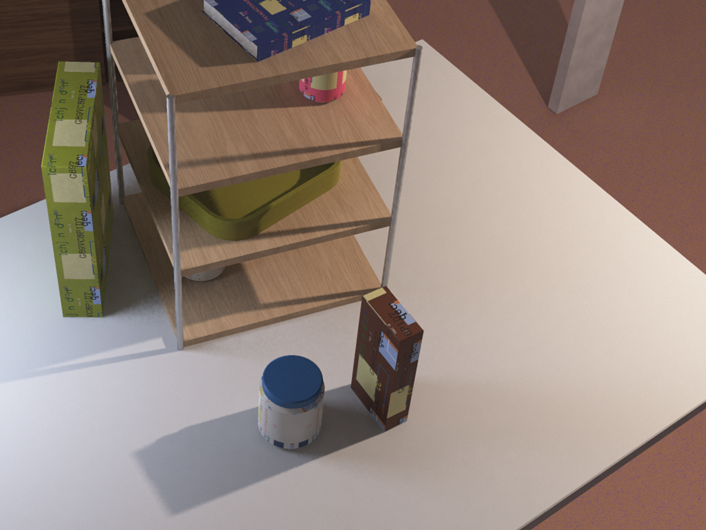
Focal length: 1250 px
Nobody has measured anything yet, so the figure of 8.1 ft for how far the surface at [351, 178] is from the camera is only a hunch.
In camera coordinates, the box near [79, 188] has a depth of 5.3 ft.
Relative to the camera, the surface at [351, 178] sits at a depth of 6 ft.
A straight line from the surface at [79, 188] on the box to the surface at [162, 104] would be 0.5 ft long.
